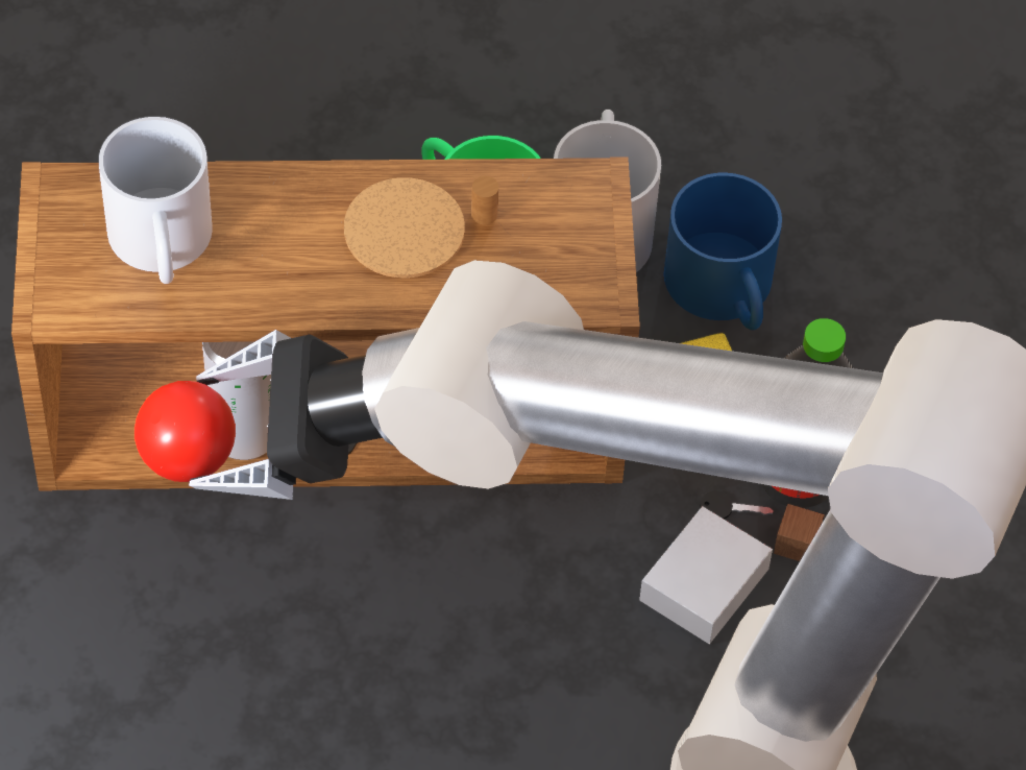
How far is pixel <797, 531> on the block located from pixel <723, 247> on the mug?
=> 1 foot
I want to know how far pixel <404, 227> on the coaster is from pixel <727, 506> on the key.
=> 1.1 feet
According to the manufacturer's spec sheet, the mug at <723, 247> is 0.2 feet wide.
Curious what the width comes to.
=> 0.2 feet
